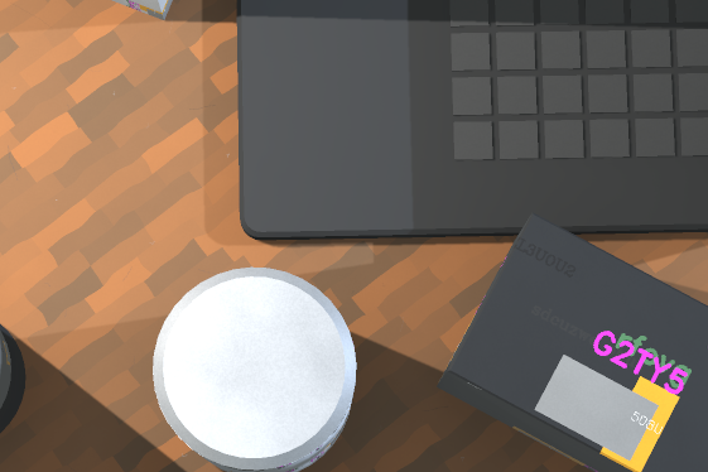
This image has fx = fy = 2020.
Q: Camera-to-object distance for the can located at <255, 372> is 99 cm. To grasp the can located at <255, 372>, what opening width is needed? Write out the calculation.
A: Depth = 99.0 cm (your figure)
Opposite edges: (170, 313), (342, 427)
Size in the image = sqrt((342 - 170)^2 + (427 - 313)^2) = 206 px
Real size = depth * size in the image / focal length = 99.0 * 206 / 2020 = 10.1 cm
